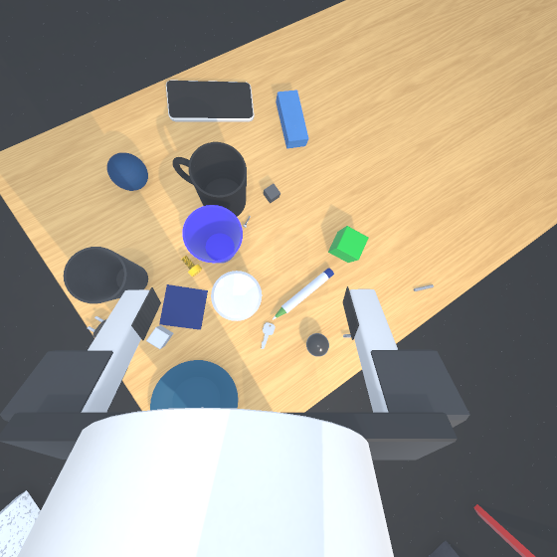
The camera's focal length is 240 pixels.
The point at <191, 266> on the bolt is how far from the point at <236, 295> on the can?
I'd say 0.141 m.
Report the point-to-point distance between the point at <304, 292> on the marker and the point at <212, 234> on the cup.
That's roughly 0.195 m.
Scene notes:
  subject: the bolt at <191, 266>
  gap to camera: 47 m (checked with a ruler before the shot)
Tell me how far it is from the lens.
It looks closer to 0.405 m, so I'd double-check that 47 m.
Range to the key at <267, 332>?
The key at <267, 332> sits about 0.429 m away.
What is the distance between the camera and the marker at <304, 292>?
Depth: 0.43 m.
